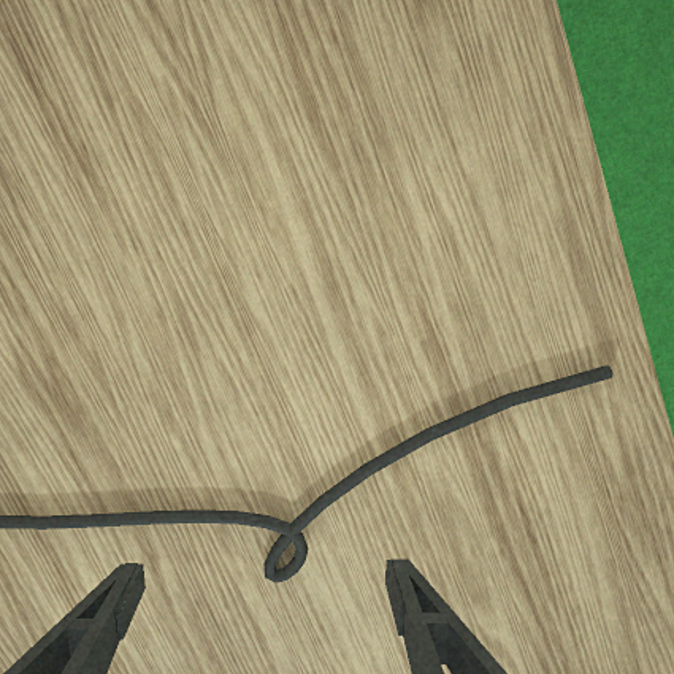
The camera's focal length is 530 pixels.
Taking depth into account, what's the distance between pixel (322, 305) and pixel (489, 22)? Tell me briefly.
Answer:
Going straight from pixel (322, 305) to pixel (489, 22) covers 0.119m.
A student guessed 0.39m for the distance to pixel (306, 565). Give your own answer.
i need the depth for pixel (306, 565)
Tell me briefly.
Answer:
The distance from the camera to pixel (306, 565) is 0.235m.
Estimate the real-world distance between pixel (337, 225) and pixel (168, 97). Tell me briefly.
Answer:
Taking depth into account, pixel (337, 225) and pixel (168, 97) are 0.079m apart.
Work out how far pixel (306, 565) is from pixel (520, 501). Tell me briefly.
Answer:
The segment joining pixel (306, 565) and pixel (520, 501) has a length of 0.1m.
